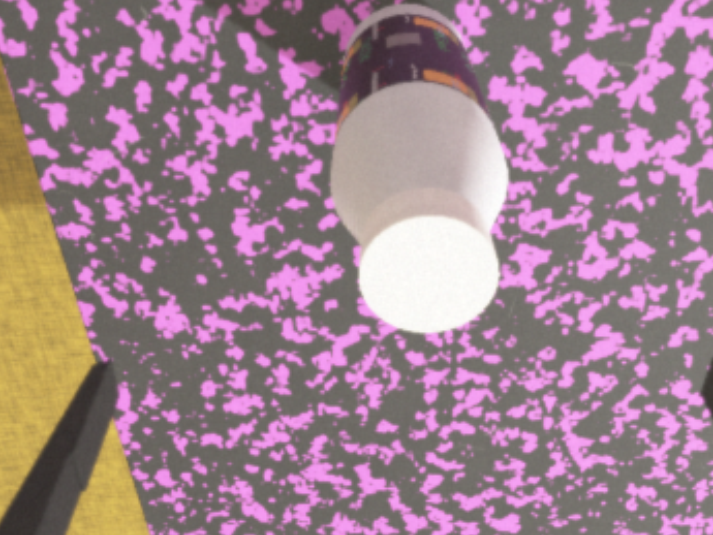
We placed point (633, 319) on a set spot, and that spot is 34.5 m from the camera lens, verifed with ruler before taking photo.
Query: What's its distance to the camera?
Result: 34.5 m can't be right. It looks like about 34.5cm.
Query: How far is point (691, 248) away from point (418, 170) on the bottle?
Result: 20.3cm
